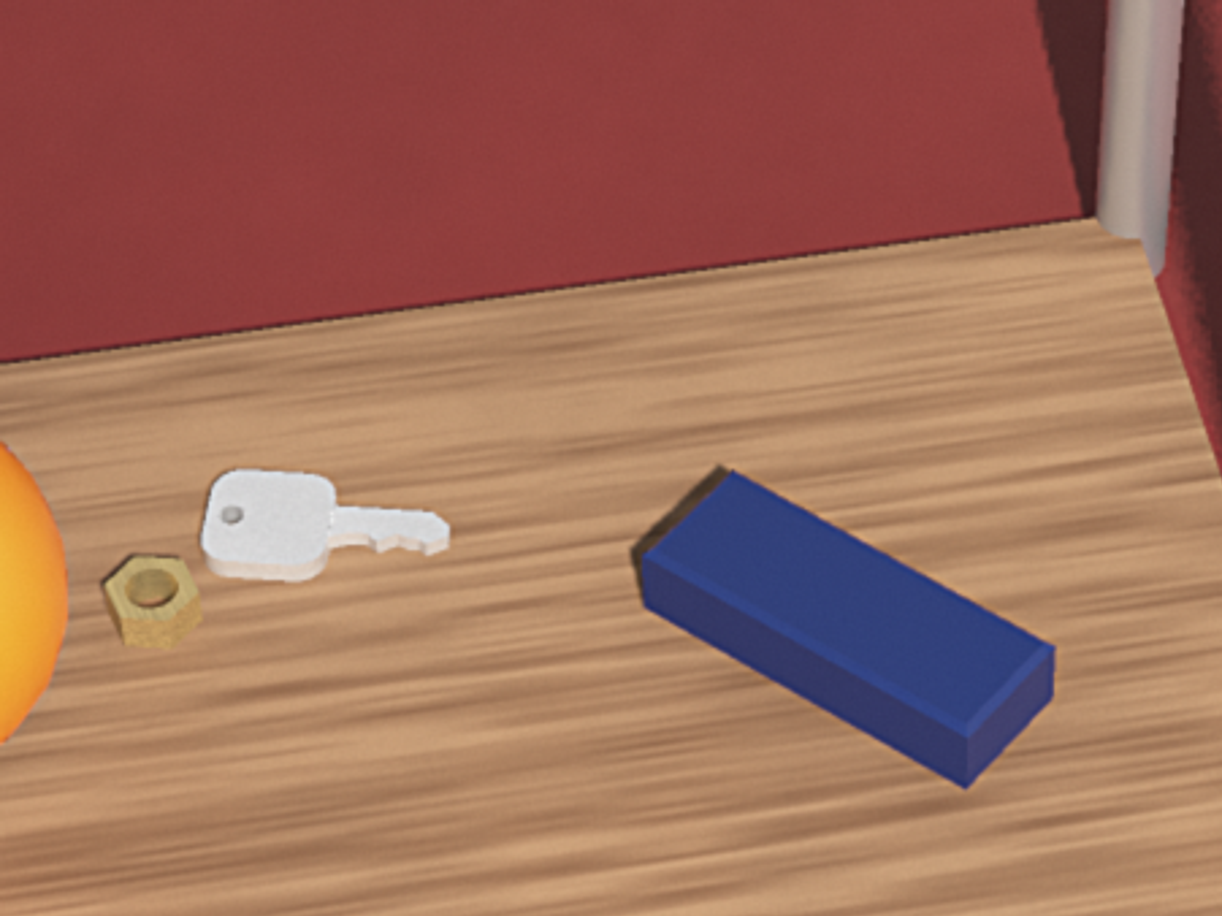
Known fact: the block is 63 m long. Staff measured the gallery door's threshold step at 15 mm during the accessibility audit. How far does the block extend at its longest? Roughly 63 mm. The 63 m figure must have the wrong number or unit.
